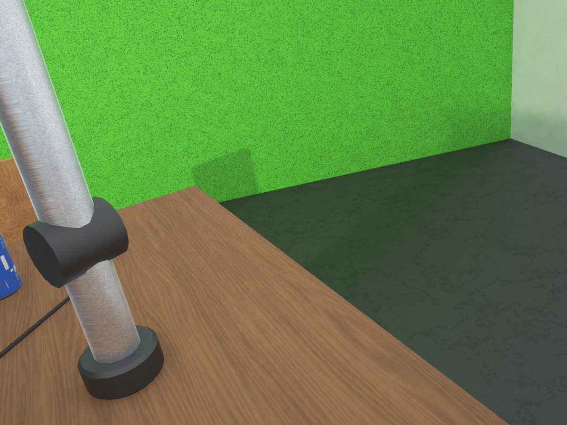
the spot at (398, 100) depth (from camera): 126.3 inches
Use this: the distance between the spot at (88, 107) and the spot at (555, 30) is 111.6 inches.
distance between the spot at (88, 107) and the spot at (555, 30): 111.6 inches
